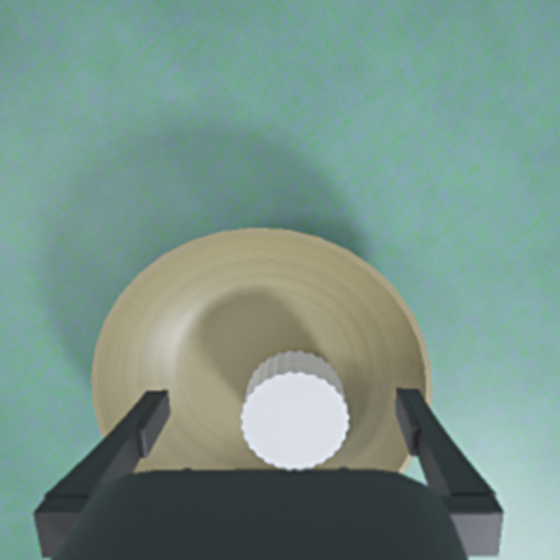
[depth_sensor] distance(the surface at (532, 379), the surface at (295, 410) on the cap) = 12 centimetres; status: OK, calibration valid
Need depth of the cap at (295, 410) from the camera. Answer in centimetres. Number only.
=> 20.1
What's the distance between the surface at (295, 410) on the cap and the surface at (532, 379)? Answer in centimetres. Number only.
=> 12
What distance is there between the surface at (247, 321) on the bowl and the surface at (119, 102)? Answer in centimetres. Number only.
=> 10.7
